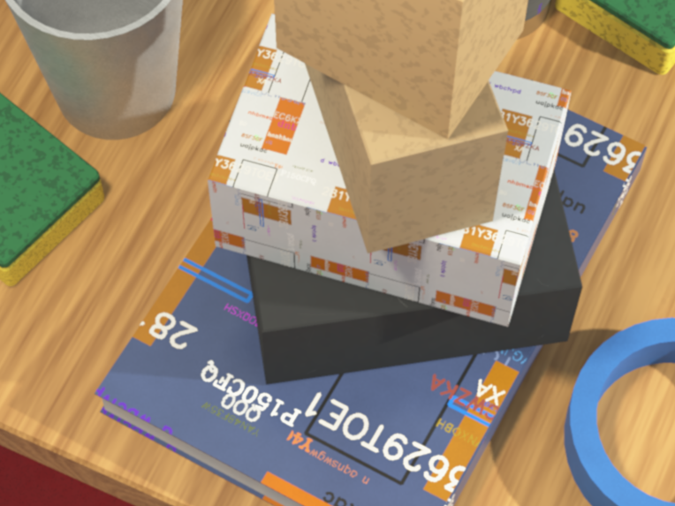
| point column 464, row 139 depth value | 65.8 cm |
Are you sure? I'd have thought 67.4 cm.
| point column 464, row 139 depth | 65.8 cm |
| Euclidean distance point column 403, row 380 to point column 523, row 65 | 18.9 cm |
